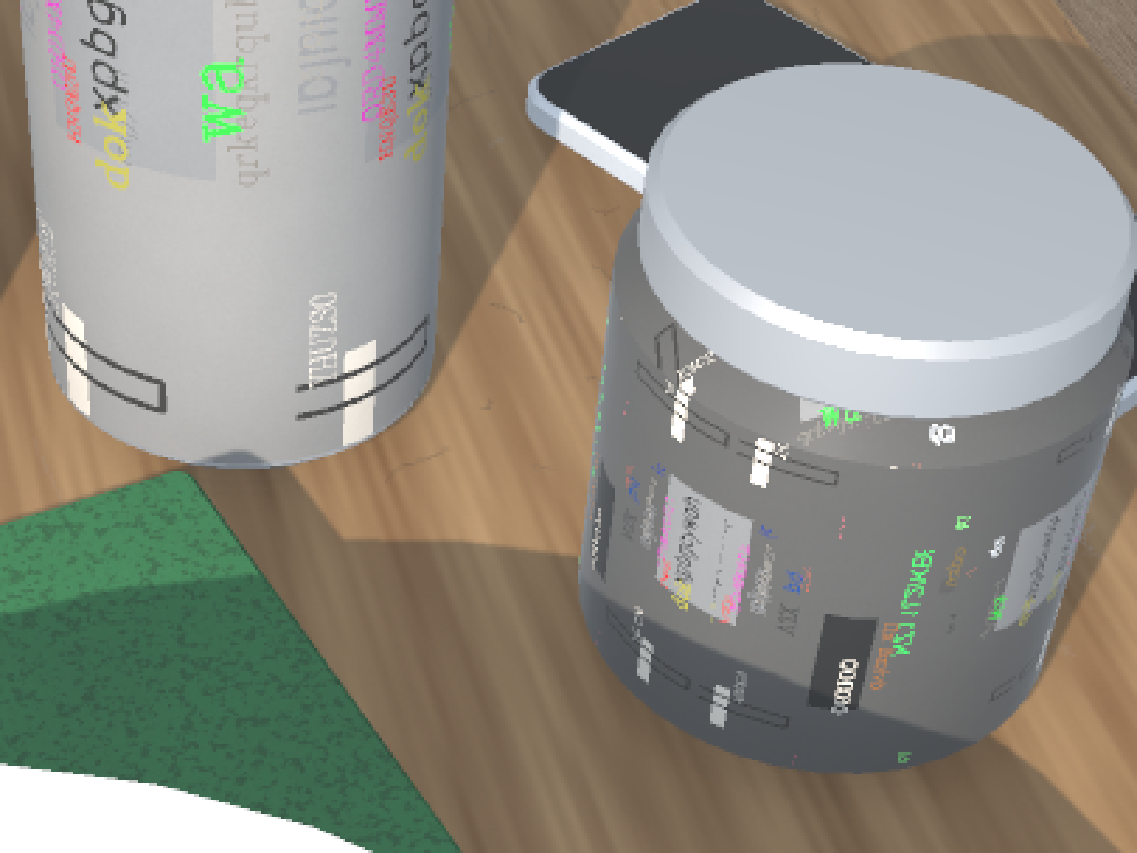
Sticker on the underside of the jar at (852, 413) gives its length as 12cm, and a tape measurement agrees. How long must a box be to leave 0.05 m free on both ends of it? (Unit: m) 0.22
